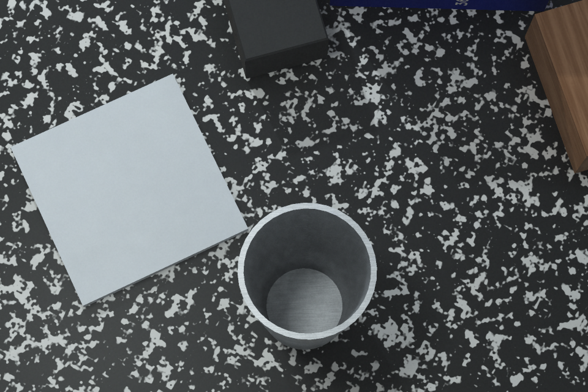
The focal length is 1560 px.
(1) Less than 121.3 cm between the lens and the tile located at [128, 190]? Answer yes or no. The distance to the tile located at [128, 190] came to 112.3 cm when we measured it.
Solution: Yes.
